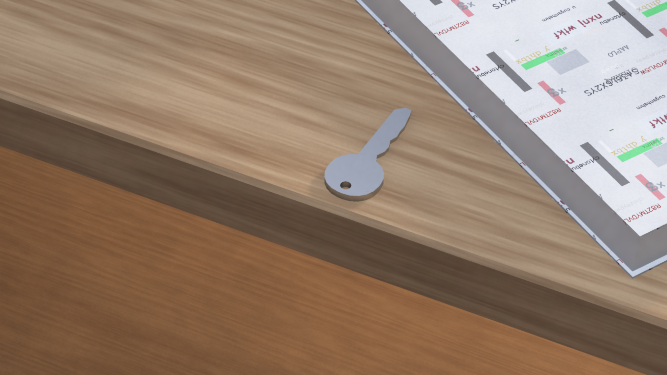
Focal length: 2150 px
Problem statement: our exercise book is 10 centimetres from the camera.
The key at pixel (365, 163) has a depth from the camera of 77.6 centimetres.
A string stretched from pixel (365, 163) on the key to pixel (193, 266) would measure 102 centimetres.
